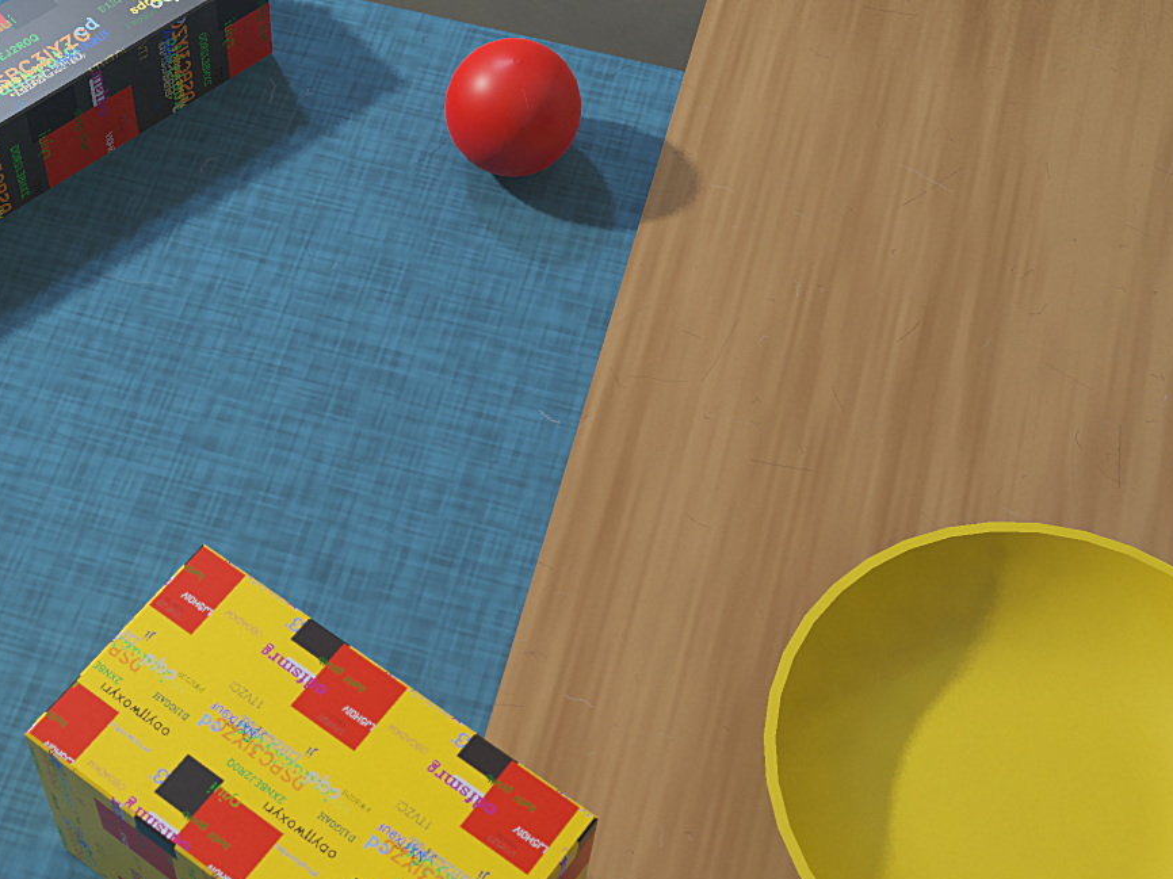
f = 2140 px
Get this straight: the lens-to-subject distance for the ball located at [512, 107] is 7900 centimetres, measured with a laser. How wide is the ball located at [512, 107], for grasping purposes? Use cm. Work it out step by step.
7900 centimetres can't be right, so I'll go by the picture.
Distance ≈ 66.4 cm
Opposite edges: (446, 107), (580, 107)
Apparent size = 580 − 446 = 134 px
True size = distance × apparent size / focal length = 66.4 × 134 / 2140 = 4.2 cm
